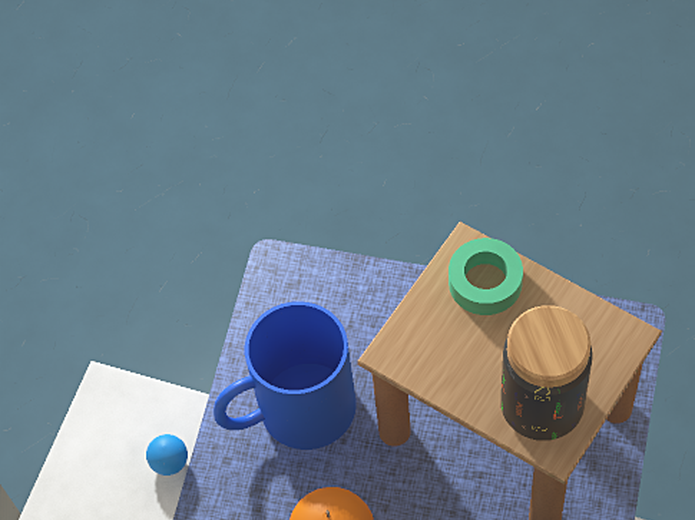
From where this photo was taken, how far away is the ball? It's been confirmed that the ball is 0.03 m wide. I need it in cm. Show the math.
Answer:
Physical size ≈ 3.0 cm (your figure)
Endpoints: (146, 454), (187, 454)
Apparent size = 187 - 146 = 41 px
Focal length ≈ 1620 px
Distance from the camera = focal length · physical size / apparent size = 1620 · 3.0 / 41 = 118.5 cm
